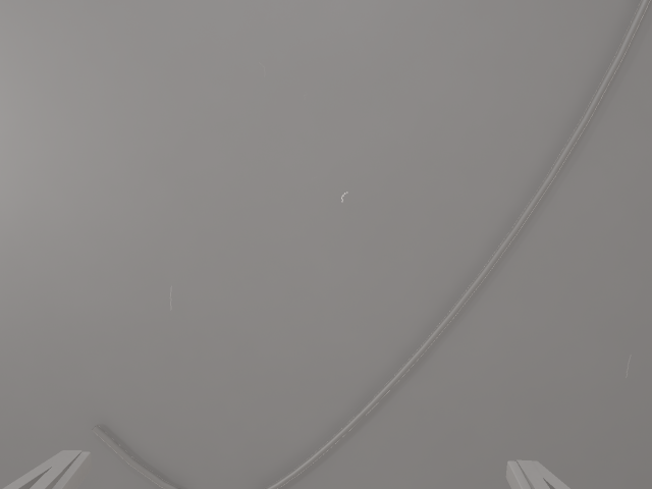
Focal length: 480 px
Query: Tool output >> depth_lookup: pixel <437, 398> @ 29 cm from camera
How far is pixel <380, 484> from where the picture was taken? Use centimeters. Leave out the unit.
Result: 30
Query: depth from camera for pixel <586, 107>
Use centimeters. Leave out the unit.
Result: 26
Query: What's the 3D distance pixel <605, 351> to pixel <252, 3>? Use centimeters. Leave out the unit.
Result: 27.8
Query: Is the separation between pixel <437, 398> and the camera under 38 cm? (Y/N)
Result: Y
